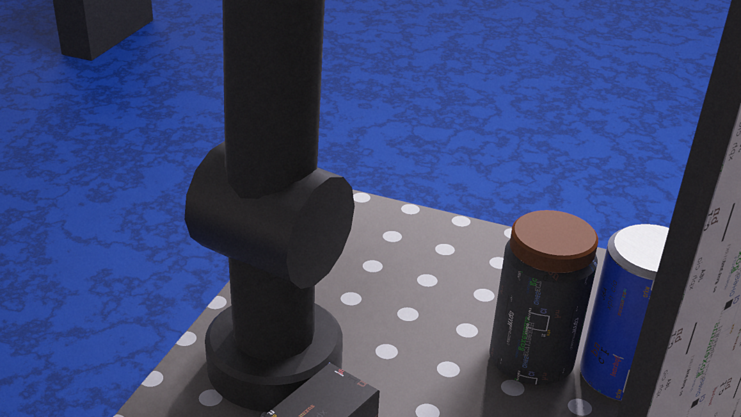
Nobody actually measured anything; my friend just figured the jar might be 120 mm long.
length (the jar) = 132 mm
